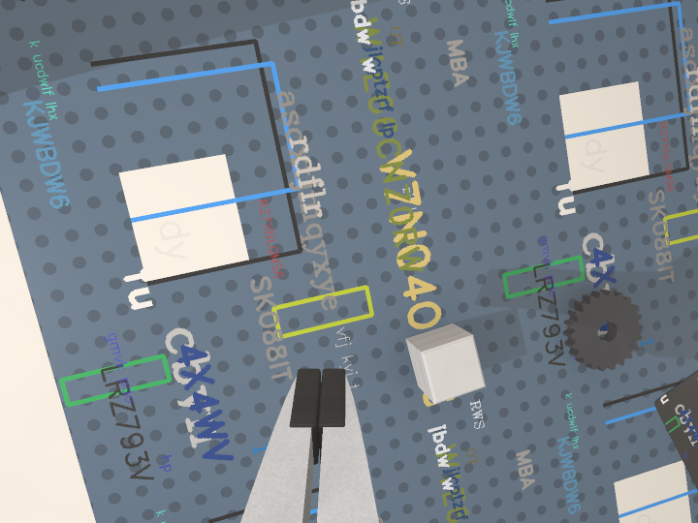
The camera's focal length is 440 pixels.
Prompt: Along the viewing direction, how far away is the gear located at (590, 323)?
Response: About 26.2 centimeters.

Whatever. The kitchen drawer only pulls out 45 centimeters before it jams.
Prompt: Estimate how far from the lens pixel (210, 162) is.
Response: About 22.6 centimeters.

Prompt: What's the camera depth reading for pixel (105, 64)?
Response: About 21.4 centimeters.

